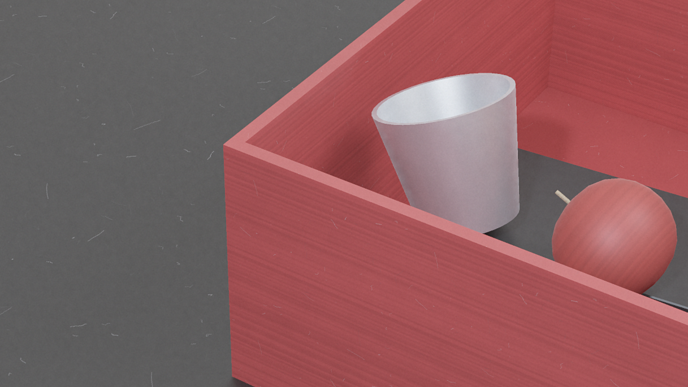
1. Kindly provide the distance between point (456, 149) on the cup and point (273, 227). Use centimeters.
My estimate is 11.2 centimeters.
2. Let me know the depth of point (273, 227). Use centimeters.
Depth: 98.4 centimeters.
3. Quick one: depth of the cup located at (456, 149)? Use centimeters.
About 100.1 centimeters.
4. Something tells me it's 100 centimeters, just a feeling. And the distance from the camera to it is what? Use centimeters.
The depth is 100.1 centimeters.
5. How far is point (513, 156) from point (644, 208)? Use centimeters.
Roughly 8.9 centimeters.
